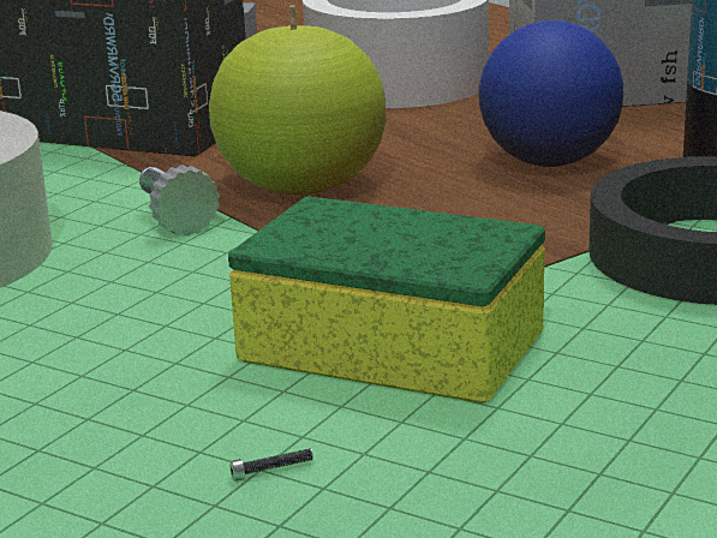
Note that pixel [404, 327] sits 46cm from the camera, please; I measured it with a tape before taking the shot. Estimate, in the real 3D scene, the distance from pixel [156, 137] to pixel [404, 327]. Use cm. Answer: It comes to 27.9 centimeters.
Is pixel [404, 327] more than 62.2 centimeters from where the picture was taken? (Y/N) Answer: N
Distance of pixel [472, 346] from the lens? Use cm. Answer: The depth is 45.2 centimeters.
